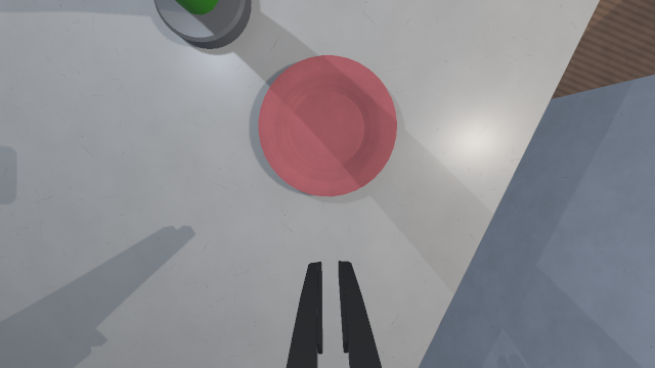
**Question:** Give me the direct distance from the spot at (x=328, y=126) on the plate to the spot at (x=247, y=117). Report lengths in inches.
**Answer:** roughly 3 inches

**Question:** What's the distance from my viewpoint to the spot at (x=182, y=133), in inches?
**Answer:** The spot at (x=182, y=133) sits about 11 inches away.

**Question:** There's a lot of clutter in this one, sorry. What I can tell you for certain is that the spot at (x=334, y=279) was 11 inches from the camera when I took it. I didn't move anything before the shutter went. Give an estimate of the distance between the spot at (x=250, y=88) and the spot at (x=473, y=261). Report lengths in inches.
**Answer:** 28 inches

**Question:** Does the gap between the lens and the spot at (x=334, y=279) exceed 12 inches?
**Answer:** No.

